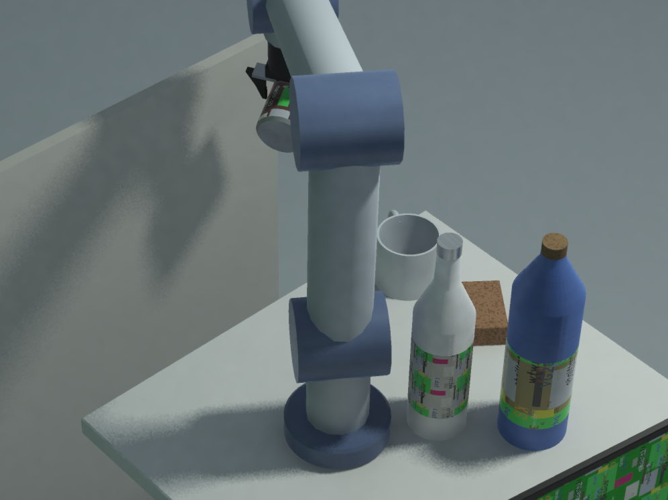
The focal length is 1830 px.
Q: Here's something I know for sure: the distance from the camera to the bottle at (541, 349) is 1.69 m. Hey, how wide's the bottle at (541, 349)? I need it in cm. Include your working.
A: Distance: about 169.0 cm, as given
Endpoints: (507, 337), (578, 346)
Size in the image = sqrt((578 - 507)^2 + (346 - 337)^2) = 72 px
Physical size = distance * size in the image / focal length = 169.0 * 72 / 1830 = 6.6 cm
